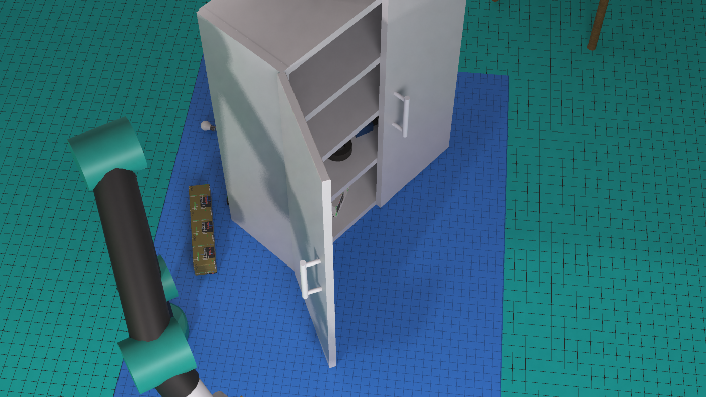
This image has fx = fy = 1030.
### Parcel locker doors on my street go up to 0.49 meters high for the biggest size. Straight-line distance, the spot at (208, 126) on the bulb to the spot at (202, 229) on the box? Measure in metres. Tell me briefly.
That's roughly 0.29 meters.

